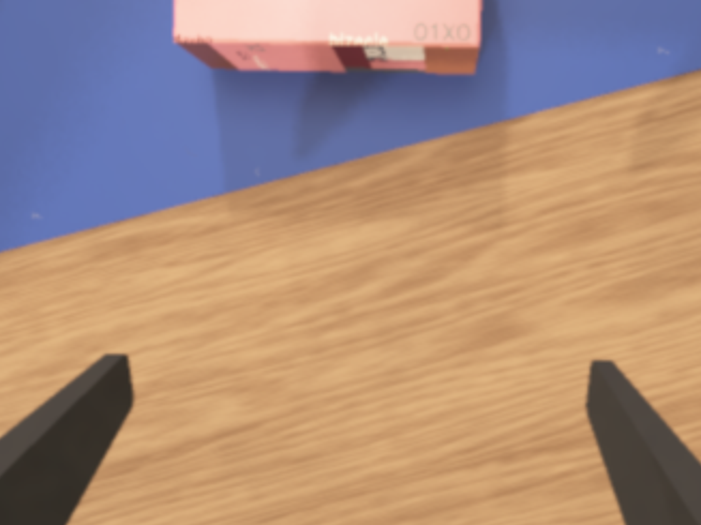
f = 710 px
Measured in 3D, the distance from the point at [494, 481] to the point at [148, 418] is 4.6 inches.
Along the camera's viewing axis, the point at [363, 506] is 9.3 inches out.
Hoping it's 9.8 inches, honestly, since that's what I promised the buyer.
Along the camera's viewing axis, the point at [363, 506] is 9.3 inches out.
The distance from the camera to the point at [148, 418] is 9.7 inches.
